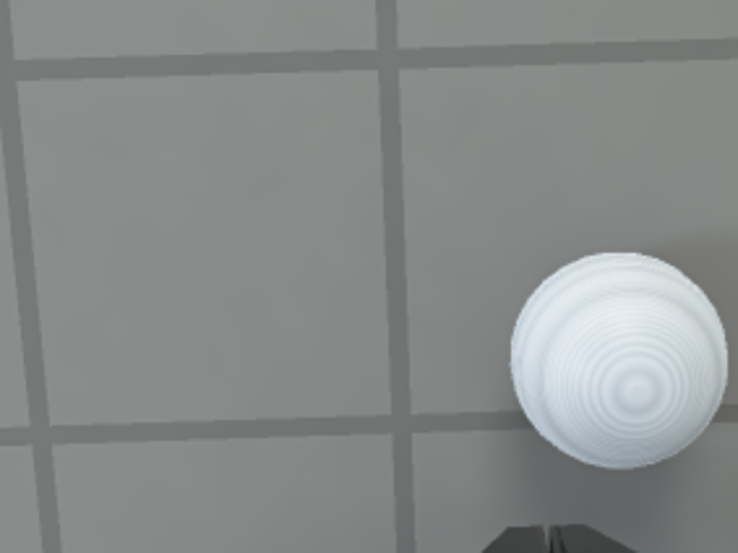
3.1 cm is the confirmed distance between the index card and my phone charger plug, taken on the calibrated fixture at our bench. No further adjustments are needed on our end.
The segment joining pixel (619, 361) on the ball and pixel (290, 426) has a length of 5.2 cm.
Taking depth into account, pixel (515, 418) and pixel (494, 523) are 1.6 cm apart.
